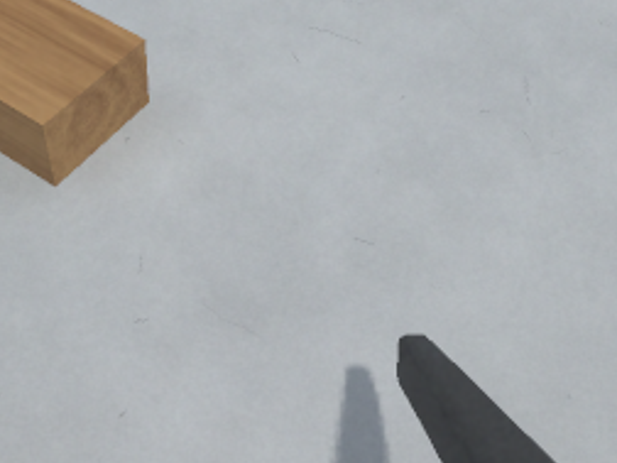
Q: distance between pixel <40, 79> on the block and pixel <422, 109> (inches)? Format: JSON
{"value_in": 3.9}

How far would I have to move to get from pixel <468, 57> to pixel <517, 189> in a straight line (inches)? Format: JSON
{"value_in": 1.9}

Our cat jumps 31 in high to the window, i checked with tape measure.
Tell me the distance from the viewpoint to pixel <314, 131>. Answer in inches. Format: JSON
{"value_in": 8.6}

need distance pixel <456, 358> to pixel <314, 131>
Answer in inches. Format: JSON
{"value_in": 2.7}

